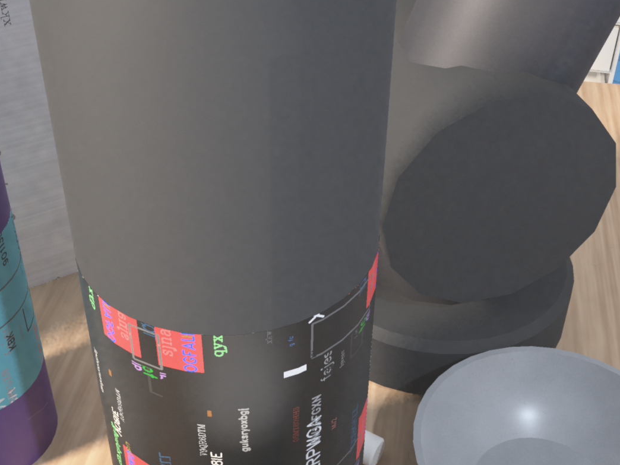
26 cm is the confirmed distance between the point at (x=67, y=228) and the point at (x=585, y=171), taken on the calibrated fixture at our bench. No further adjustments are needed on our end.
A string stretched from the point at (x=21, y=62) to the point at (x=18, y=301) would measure 12 cm.
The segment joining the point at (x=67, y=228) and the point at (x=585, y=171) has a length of 26 cm.
